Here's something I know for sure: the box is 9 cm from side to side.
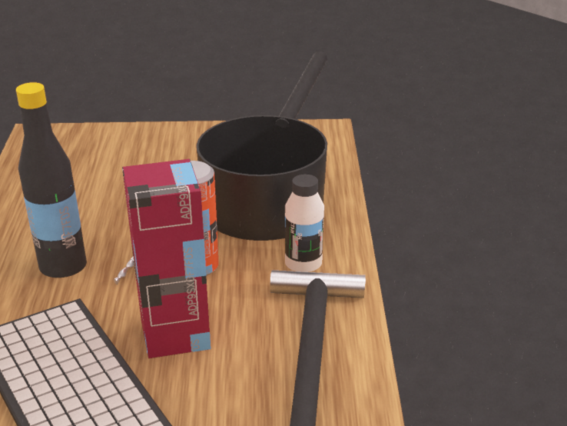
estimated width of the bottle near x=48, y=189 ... 7.3 cm
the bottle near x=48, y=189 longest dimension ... 29.5 cm
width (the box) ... 9 cm
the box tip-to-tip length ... 26.2 cm
